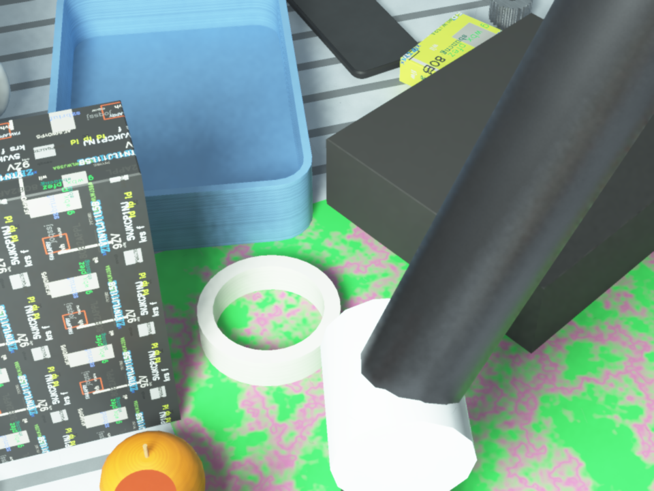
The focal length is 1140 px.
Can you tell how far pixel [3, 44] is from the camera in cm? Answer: 102.9 cm
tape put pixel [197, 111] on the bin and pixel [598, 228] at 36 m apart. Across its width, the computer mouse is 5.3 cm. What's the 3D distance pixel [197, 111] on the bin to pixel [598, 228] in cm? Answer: It looks closer to 36.1 cm, so I'd double-check that 36 m.
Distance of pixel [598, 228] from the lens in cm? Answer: 76.7 cm
